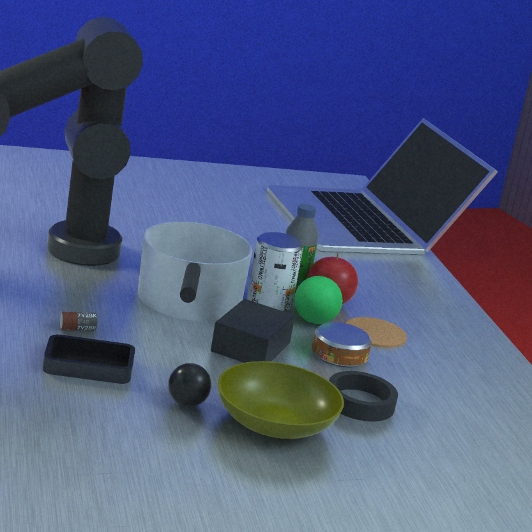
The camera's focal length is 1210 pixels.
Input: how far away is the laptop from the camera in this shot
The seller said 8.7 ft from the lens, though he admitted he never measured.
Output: 7.9 ft or so.
